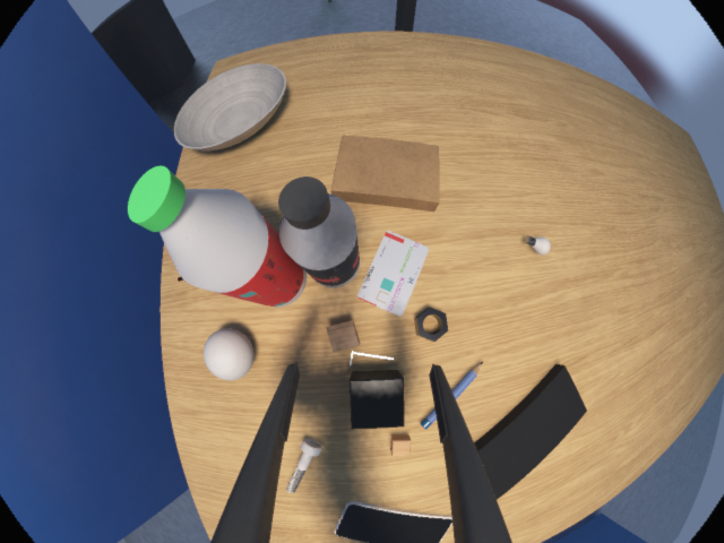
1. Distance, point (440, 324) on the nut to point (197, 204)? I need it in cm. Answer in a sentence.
The segment joining point (440, 324) on the nut and point (197, 204) has a length of 24.8 centimeters.
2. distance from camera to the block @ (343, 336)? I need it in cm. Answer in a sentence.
Measured from the camera, the block @ (343, 336) is 24.7 centimeters away.
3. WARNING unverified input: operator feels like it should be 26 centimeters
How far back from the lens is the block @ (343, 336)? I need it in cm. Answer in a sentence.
Along the camera's viewing axis, the block @ (343, 336) is 24.7 centimeters out.
